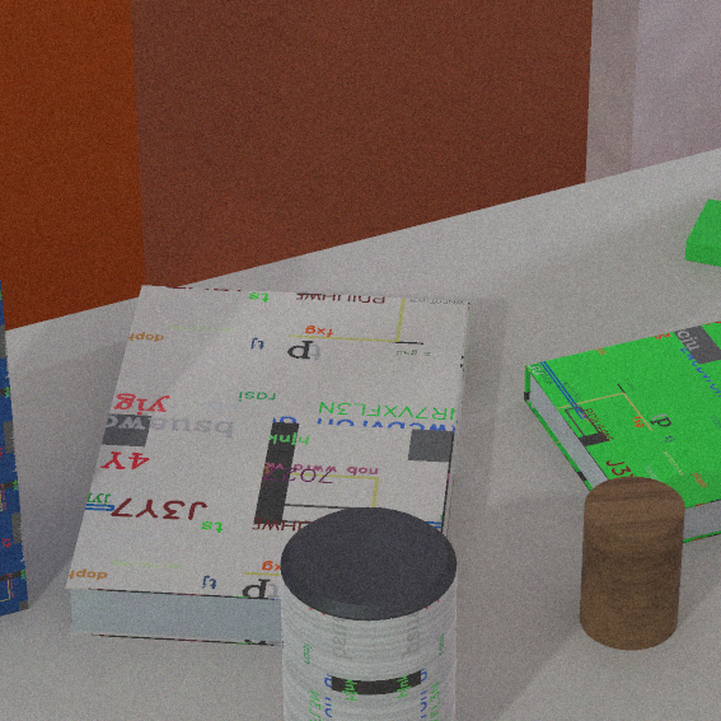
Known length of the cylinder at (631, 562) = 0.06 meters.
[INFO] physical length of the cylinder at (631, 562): 0.06 meters.
